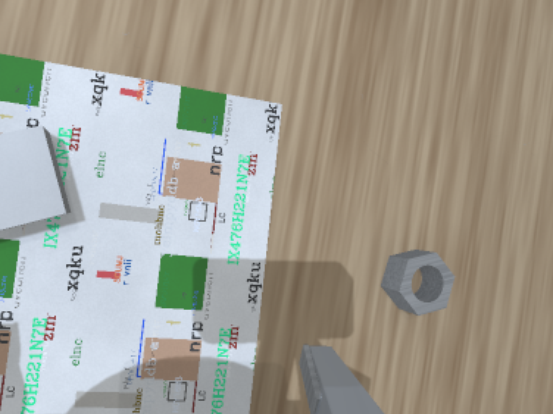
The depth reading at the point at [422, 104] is 218 mm.
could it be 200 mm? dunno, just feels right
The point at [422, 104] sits 218 mm from the camera.
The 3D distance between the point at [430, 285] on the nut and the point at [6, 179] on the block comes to 187 mm.
